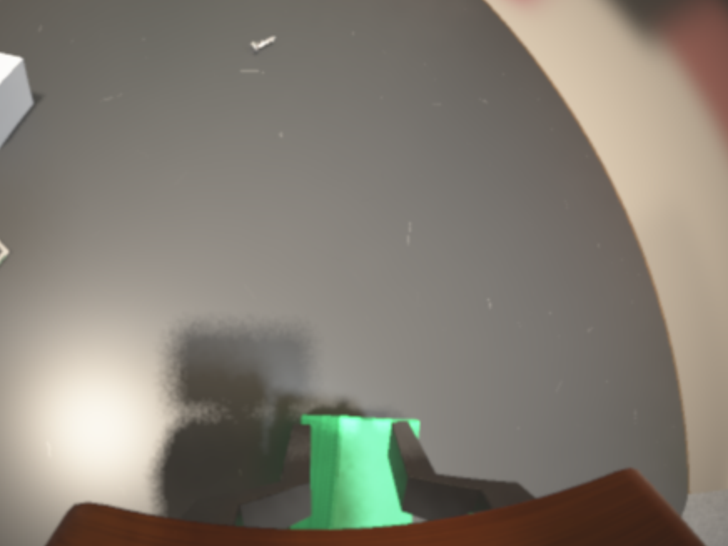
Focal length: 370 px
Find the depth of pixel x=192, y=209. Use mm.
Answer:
Around 160 mm.
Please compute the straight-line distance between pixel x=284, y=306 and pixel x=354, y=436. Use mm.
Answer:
Around 71 mm.
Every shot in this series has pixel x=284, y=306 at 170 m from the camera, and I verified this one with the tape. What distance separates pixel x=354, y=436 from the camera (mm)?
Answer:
Around 122 mm.
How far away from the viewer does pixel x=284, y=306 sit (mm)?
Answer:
Roughly 168 mm. The 170 m figure must have the wrong number or unit.
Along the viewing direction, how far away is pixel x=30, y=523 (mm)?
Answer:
Around 77 mm.
